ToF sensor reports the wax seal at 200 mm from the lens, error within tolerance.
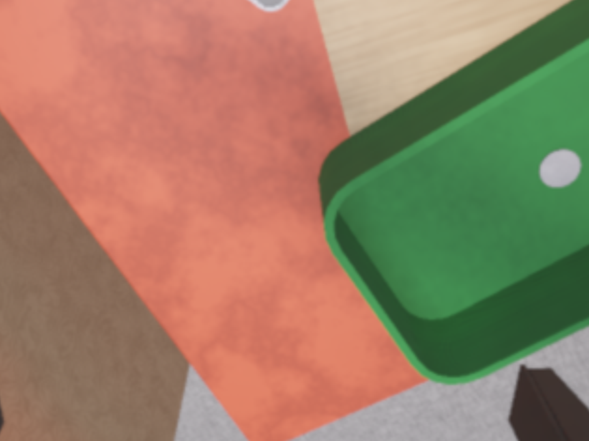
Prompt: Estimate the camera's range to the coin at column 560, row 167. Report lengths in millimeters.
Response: 408 mm

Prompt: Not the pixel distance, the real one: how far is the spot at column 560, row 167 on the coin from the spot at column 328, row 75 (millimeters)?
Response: 147 mm

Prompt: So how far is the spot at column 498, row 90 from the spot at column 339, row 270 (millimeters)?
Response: 160 mm

